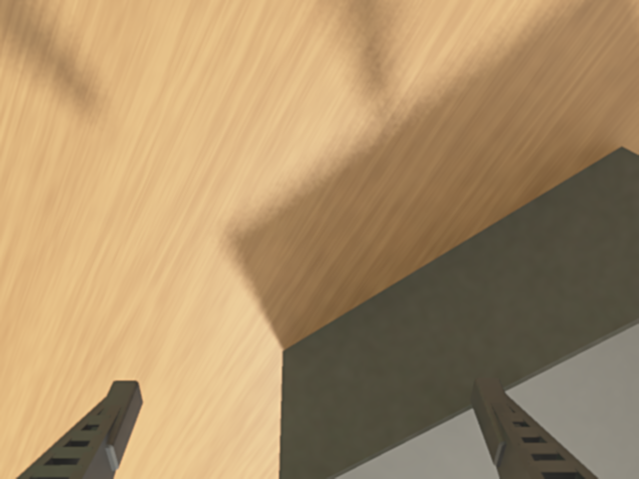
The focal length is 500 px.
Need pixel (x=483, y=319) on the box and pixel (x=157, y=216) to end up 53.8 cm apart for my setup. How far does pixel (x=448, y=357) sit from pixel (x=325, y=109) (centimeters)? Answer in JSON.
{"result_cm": 9.2}
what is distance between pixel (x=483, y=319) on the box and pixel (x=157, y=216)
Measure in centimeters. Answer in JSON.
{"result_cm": 12.2}
